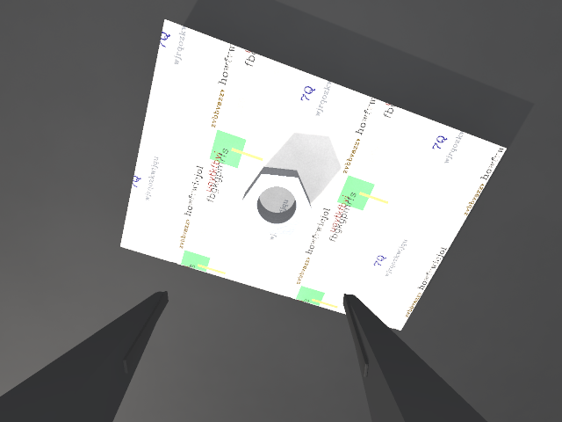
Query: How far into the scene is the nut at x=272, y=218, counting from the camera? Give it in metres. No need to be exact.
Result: about 0.22 metres
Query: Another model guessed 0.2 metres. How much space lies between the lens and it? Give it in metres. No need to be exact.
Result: about 0.22 metres
